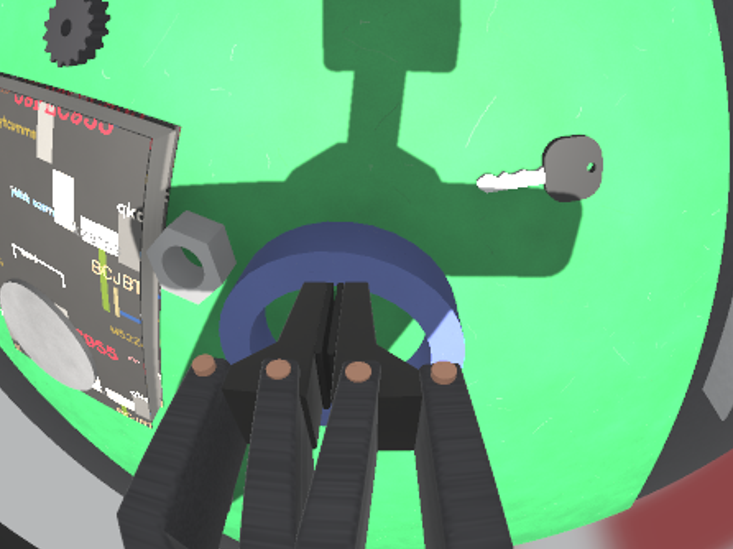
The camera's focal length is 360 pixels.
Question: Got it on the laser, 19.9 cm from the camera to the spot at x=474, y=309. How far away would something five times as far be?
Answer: 99.5 cm.

